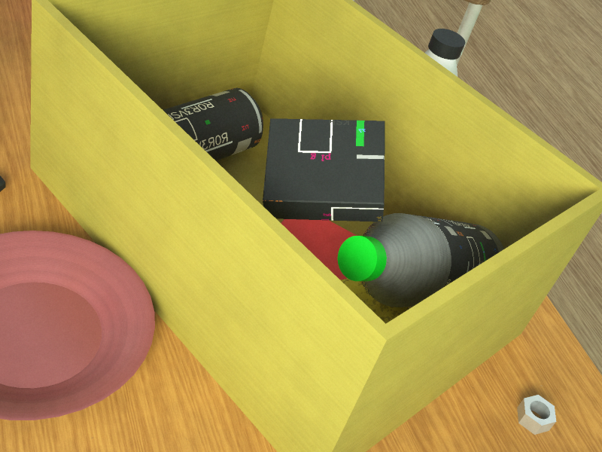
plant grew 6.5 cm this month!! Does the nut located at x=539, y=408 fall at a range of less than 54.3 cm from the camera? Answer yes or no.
No
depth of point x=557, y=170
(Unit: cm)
It's 62.1 cm away.
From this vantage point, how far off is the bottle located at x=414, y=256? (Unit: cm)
About 54.9 cm from the camera.
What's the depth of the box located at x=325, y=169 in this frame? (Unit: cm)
56.6 cm, roughly.
